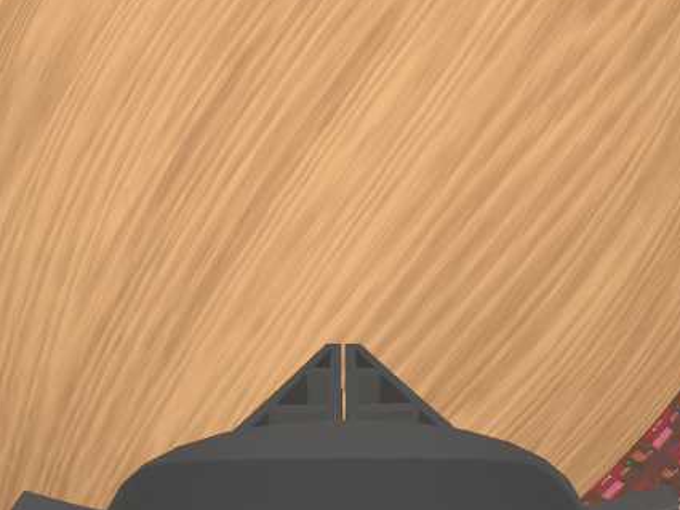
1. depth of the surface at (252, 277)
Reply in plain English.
The distance between the lens and the surface at (252, 277) is 14.8 centimetres.
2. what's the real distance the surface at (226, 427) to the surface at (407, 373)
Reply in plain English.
In the real scene, the surface at (226, 427) and the surface at (407, 373) are separated by 7.4 centimetres, point to point.
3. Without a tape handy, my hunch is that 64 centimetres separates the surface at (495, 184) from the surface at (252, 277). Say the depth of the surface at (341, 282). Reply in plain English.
The depth of the surface at (341, 282) is 14.8 centimetres.
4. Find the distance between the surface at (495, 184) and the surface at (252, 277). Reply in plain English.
The Euclidean distance from the surface at (495, 184) to the surface at (252, 277) measures 8.7 centimetres.
